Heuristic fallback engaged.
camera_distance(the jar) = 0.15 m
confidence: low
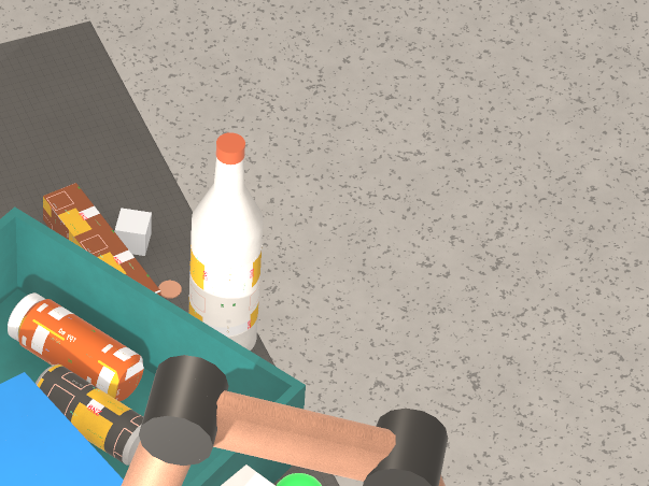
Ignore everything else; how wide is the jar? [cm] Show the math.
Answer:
Distance ≈ 355.7 cm
Edge pixels: (63, 366), (89, 324)
Size in the image = sqrt((89 - 63)^2 + (366 - 324)^2) = 49 px
Focal length ≈ 3300 px
Actual size = distance * size in the image / focal length = 355.7 * 49 / 3300 = 5.3 cm
